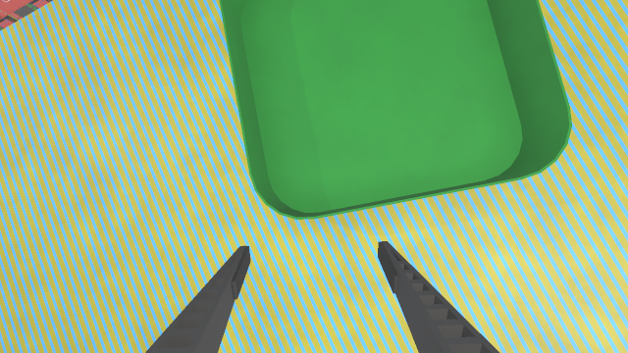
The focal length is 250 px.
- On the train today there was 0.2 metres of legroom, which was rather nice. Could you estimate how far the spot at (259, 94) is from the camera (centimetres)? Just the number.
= 31.7
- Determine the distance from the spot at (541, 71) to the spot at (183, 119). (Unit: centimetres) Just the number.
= 39.7
